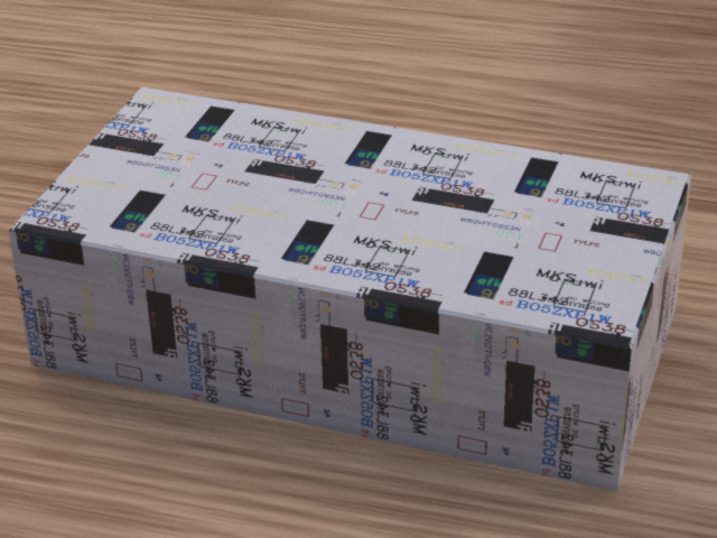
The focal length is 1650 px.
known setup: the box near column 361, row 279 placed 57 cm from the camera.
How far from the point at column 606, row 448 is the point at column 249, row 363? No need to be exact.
The segment joining the point at column 249, row 363 and the point at column 606, row 448 has a length of 13 cm.

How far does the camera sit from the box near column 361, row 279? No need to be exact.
The box near column 361, row 279 is at a depth of 57 cm.

